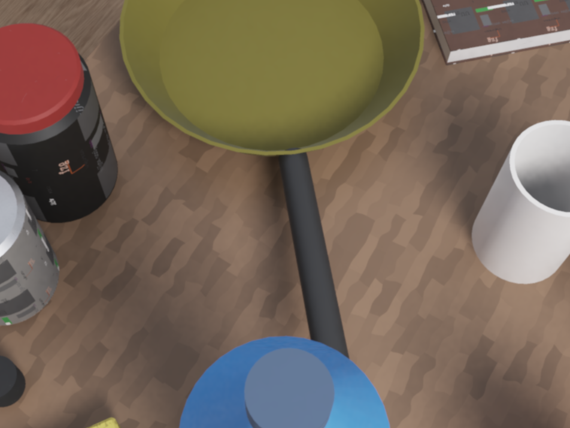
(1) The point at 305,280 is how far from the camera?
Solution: about 22.7 inches
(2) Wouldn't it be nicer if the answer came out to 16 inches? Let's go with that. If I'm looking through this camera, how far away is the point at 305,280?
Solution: about 22.7 inches
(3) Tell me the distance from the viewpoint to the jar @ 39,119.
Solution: about 21 inches
